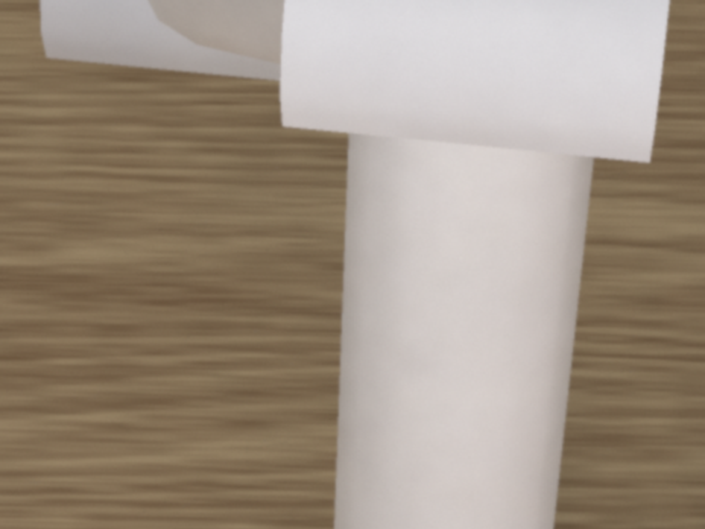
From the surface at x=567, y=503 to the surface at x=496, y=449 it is 19.1 inches.
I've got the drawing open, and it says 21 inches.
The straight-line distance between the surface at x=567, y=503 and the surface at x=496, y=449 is 21 inches.
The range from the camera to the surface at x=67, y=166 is 74.4 inches.
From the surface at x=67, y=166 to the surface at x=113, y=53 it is 18.8 inches.
